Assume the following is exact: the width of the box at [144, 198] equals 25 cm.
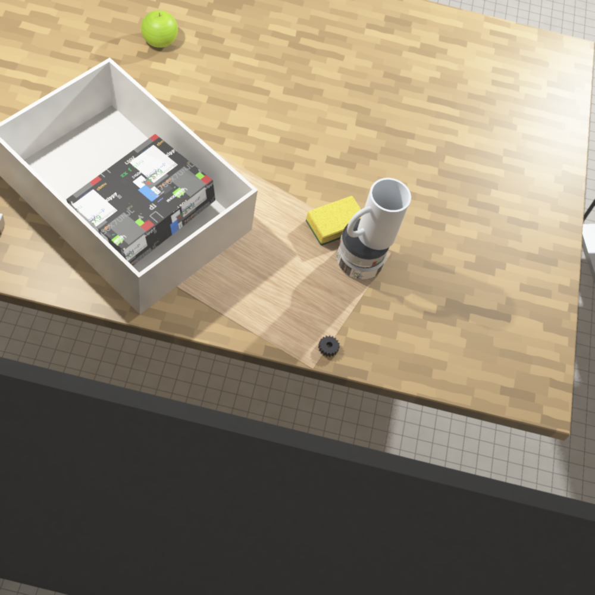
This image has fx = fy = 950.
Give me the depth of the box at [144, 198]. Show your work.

True size = 25.0 cm, as given
Endpoints: (99, 232), (189, 161)
Apparent size = sqrt((189 - 99)**2 + (232 - 161)**2) = 115 px
Depth = focal length * true size / apparent size = 950 * 25.0 / 115 = 206.5 cm
